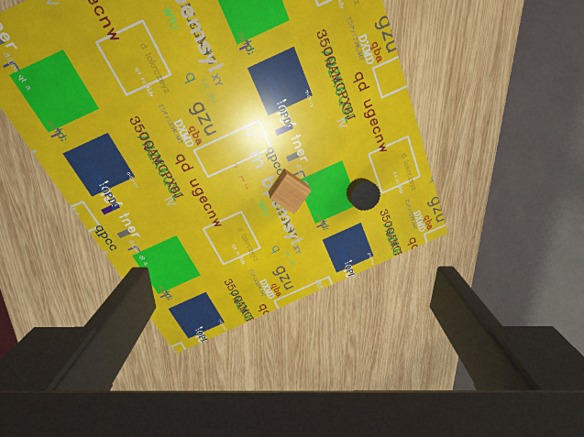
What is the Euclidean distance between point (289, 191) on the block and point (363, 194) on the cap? 84mm
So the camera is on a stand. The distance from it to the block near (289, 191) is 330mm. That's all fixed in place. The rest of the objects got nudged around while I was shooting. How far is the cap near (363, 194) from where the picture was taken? 352mm
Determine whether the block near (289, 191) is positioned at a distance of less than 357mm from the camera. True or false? true
